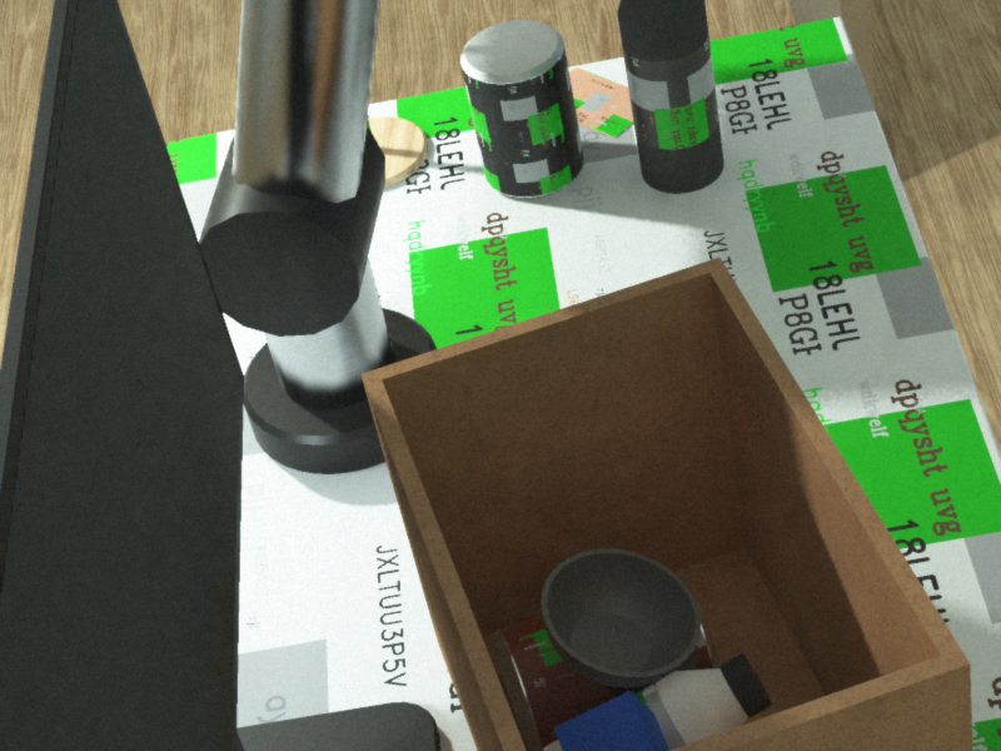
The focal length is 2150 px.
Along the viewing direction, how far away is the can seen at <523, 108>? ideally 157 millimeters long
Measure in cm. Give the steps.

Real span: about 12.6 cm
Edge pixels: (506, 21), (540, 195)
Apparent span = sqrt((540 - 506)^2 + (195 - 21)^2) = 177 px
Distance from the camera = focal length * real span / apparent span = 2150 * 12.6 / 177 = 153.1 cm
